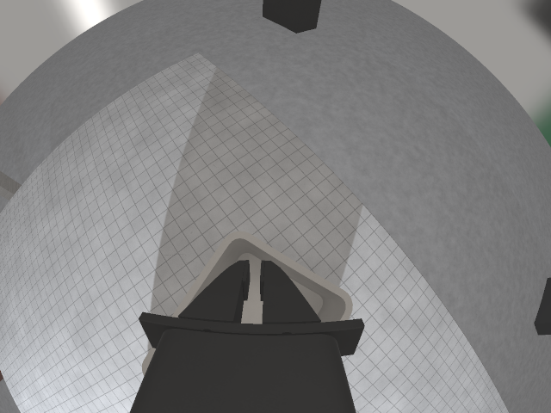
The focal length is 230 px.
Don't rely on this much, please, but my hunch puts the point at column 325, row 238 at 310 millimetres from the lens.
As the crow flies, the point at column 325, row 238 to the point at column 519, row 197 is 2342 millimetres.
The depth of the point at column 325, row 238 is 271 millimetres.
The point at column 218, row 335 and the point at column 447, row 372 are 353 millimetres apart.
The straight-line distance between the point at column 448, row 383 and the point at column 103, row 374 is 486 millimetres.
